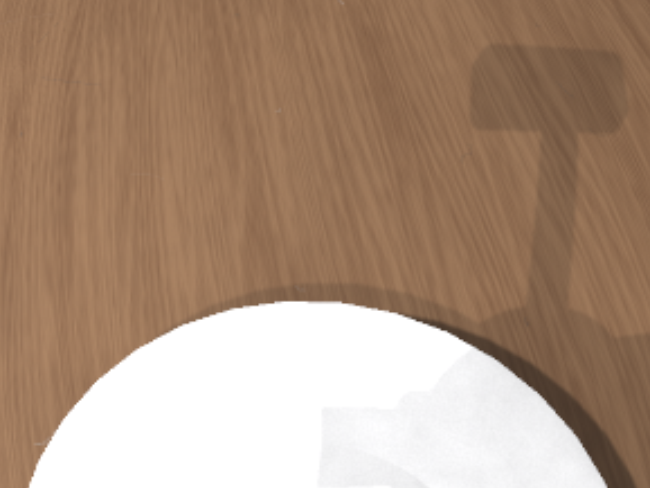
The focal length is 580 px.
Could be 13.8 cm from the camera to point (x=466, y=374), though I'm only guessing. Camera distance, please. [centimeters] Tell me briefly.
Close to 17.5 cm.
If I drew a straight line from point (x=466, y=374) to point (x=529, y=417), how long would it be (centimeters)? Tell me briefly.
approx 2.4 cm
